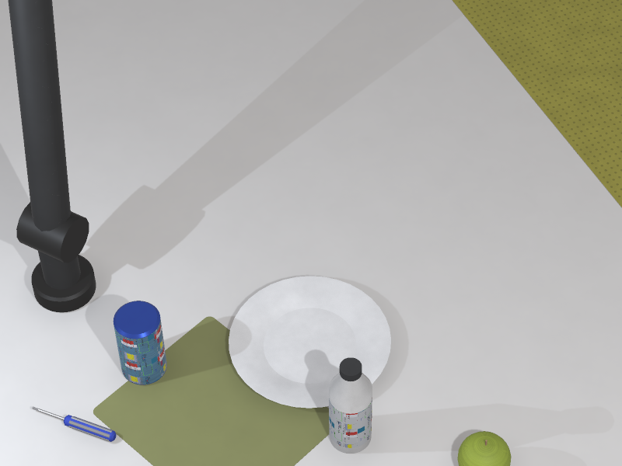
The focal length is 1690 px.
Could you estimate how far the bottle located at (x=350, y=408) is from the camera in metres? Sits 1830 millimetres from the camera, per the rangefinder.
1.83 meters
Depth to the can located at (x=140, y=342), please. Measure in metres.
Approx. 1.9 meters
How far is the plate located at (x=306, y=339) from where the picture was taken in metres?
Approx. 2 meters
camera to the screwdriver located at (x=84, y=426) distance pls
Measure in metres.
Approx. 1.91 meters
